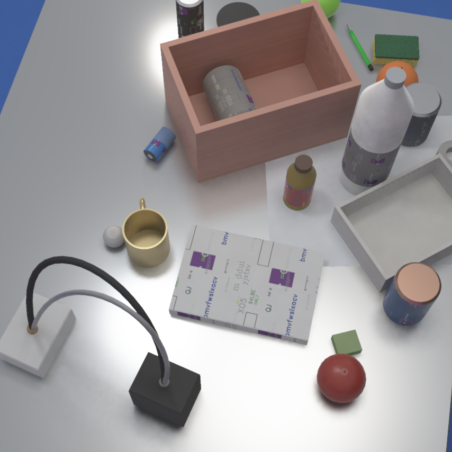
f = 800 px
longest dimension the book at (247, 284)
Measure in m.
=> 0.24 m
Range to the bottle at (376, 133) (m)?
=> 1.29 m
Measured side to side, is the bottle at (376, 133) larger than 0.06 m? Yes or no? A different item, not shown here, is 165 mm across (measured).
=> Yes
